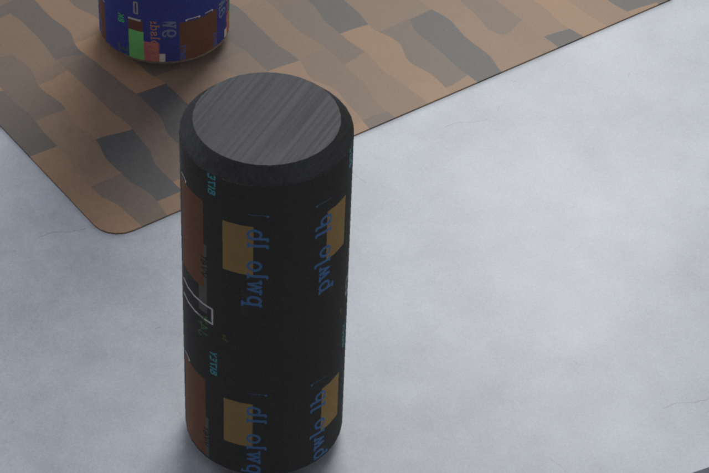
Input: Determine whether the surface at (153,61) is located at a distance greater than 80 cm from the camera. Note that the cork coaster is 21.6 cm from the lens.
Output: Yes.
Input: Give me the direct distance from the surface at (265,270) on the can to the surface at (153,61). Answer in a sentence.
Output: The surface at (265,270) on the can and the surface at (153,61) are 24.4 cm apart.
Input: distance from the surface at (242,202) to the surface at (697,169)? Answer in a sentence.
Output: In the real scene, the surface at (242,202) and the surface at (697,169) are separated by 26.8 cm, point to point.
